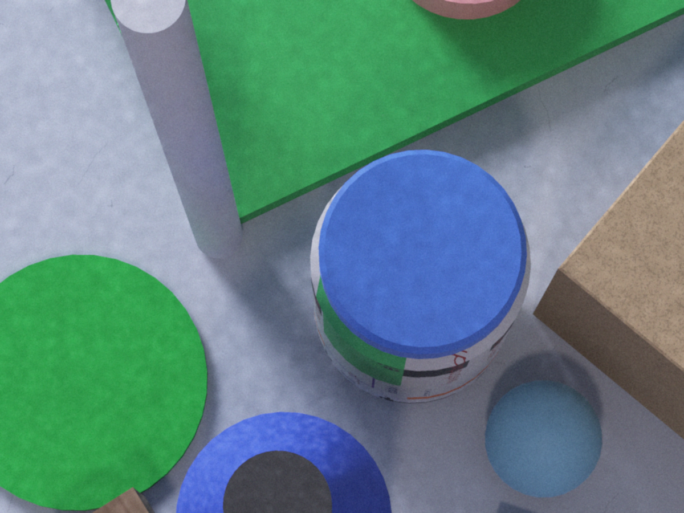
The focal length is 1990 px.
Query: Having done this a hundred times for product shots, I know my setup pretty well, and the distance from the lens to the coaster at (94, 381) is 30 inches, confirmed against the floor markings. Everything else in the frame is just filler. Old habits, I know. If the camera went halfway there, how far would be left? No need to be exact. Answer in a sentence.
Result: Going by the figure you gave, it's 15 inches.
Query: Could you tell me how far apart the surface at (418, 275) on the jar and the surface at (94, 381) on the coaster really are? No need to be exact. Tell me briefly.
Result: 6 inches
